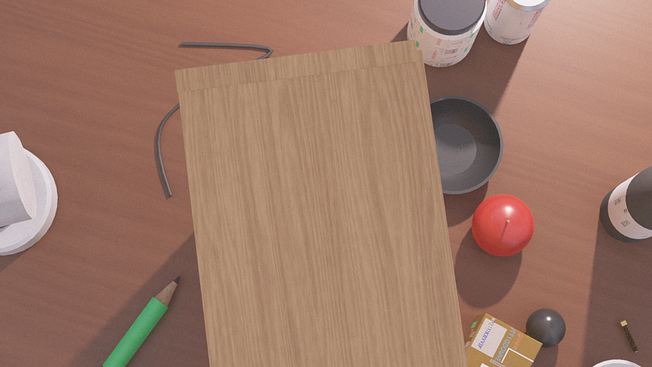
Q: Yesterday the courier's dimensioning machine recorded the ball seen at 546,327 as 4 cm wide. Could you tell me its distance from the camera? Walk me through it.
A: Real size = 4.0 cm (from the question)
Edges: (531, 313), (561, 340)
Size in pixels = √((561 − 531)² + (340 − 313)²) = 40 px
Focal length ≈ 1270 px
Distance = focal length × real size / size in pixels = 1270 × 4.0 / 40 = 127.0 cm
